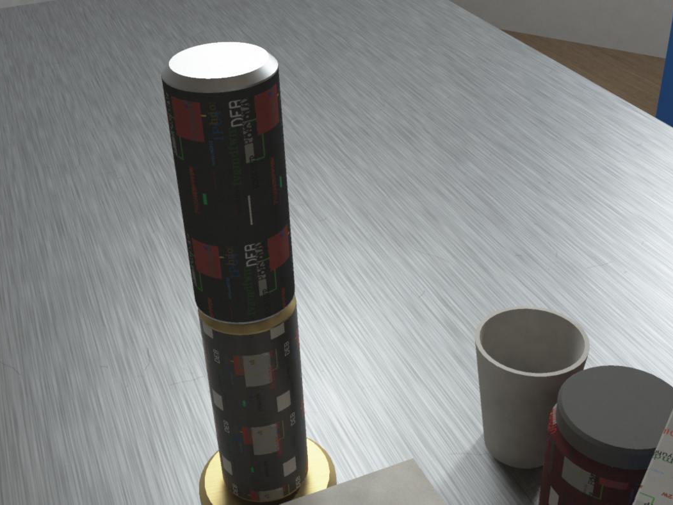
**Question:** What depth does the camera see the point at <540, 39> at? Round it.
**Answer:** 139 inches.

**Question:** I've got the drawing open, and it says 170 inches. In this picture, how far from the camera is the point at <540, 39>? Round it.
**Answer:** 170 inches.

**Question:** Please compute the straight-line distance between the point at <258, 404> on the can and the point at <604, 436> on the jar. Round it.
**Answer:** 9 inches.

